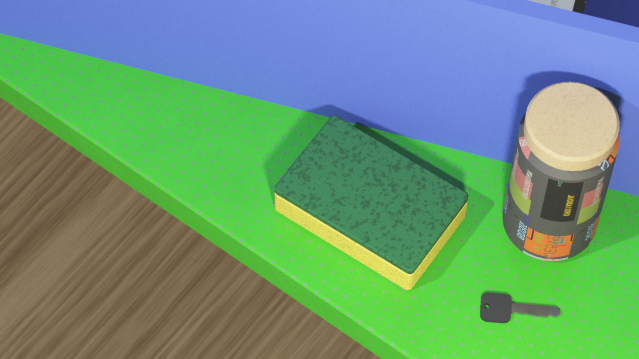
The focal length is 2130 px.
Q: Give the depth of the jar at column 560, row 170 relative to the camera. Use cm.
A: 128
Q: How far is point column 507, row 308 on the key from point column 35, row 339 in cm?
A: 97
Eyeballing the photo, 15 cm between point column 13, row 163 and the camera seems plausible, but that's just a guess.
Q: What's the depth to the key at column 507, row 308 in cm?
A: 135
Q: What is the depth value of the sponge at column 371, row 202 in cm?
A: 136
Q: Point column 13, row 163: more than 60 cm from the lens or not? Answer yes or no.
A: yes
